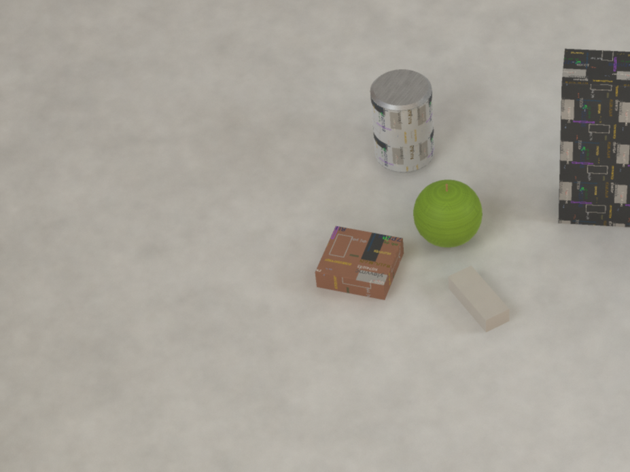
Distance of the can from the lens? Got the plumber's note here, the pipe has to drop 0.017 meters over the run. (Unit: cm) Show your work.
Real size ≈ 7.3 cm
Endpoints: (372, 122), (433, 119)
Size in the image = √((433 − 372)² + (122 − 119)²) = 61 px
Focal length ≈ 1780 px
Distance = focal length × real size / size in the image = 1780 × 7.3 / 61 = 213.0 cm
